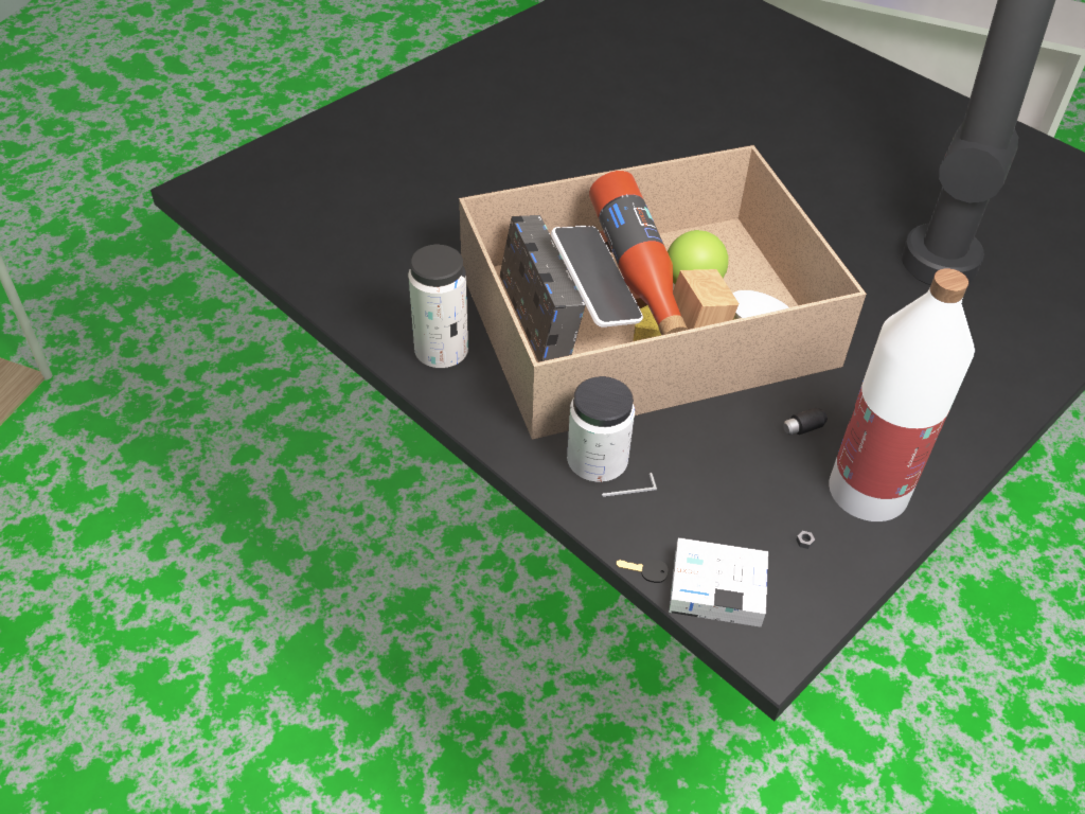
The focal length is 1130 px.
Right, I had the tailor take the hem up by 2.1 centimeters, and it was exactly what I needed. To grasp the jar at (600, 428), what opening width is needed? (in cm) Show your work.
Depth ≈ 120.2 cm
Edges: (569, 426), (632, 431)
Size in the image = √((632 - 569)² + (431 - 426)²) = 63 px
True size = depth × size in the image / focal length = 120.2 × 63 / 1130 = 6.7 cm
